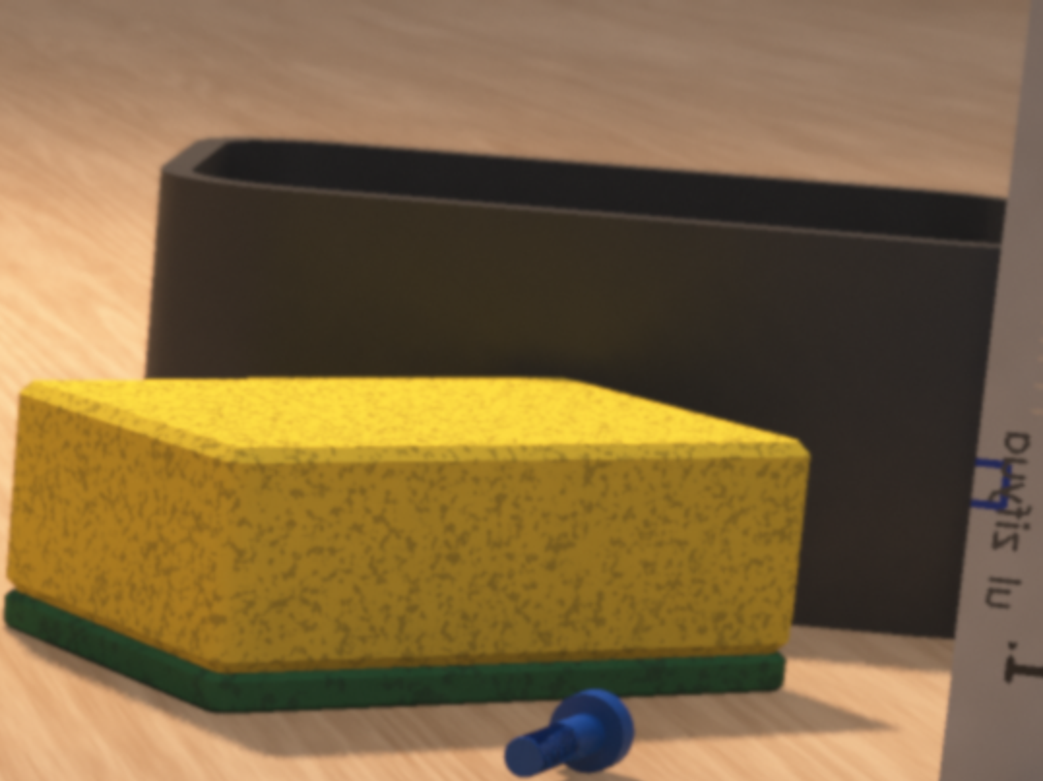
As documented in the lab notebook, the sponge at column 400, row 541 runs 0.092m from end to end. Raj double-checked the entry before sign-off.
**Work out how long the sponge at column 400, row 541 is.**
0.092m

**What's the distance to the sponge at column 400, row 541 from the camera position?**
0.505m

